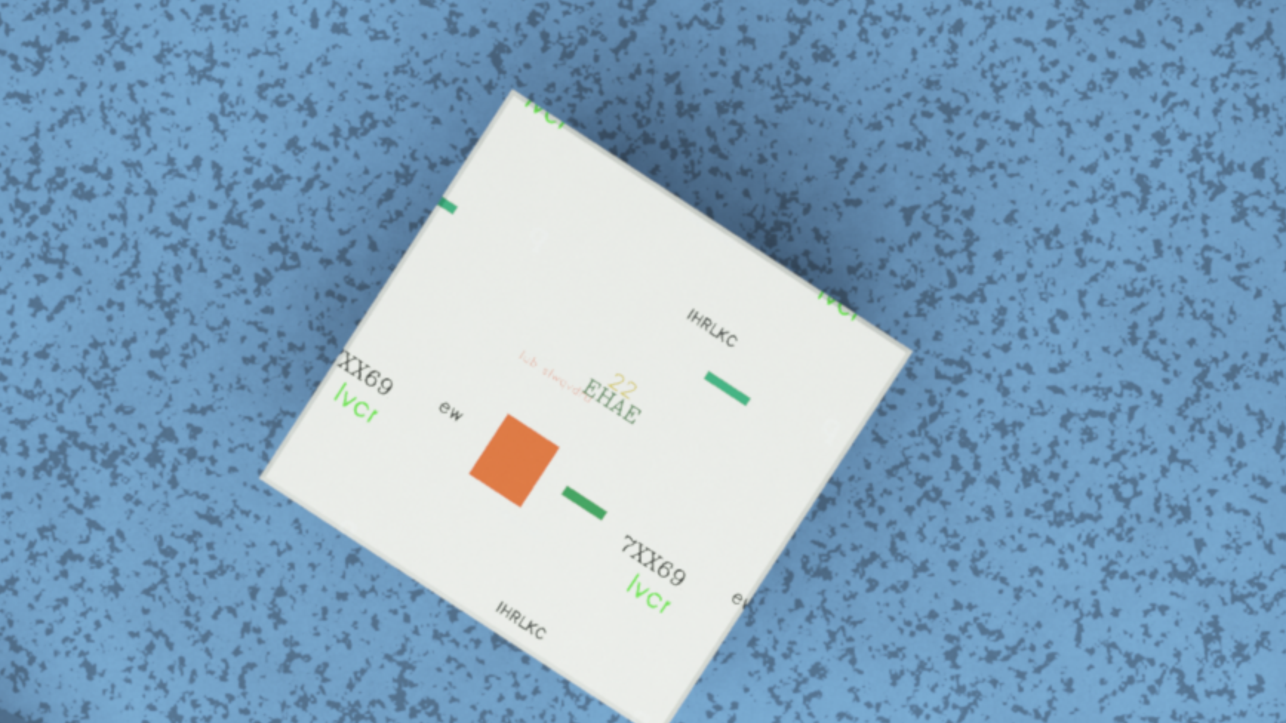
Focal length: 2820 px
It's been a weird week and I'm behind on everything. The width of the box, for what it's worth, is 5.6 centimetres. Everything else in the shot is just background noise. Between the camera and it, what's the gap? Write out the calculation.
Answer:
True size = 5.6 cm (your figure)
Edge pixels: (385, 283), (786, 545)
Size in pixels = sqrt((786 - 385)**2 + (545 - 283)**2) = 479 px
Depth = focal length * true size / size in pixels = 2820 * 5.6 / 479 = 33.0 cm
